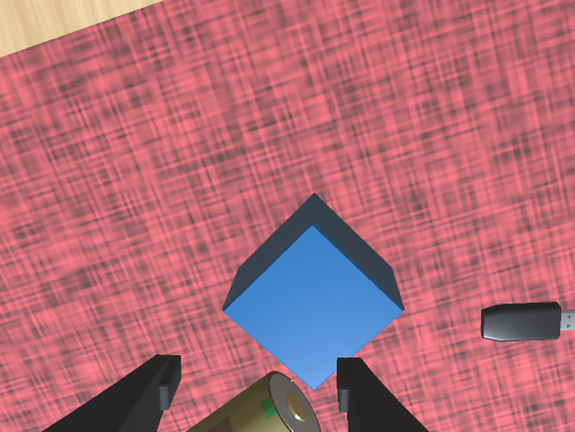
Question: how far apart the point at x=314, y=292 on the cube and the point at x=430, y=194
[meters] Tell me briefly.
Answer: Estimated: 0.062m.

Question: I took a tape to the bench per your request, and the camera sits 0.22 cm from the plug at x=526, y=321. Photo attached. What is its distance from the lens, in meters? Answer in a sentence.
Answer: I think there's been a mix-up: it looks like 0.222m, not 0.22 cm.

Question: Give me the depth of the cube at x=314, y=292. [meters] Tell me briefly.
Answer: 0.187m.

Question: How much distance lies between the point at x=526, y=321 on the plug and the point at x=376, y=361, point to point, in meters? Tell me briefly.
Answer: I get 0.059m.

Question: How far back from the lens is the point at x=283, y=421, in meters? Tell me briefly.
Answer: I'd say 0.211m.

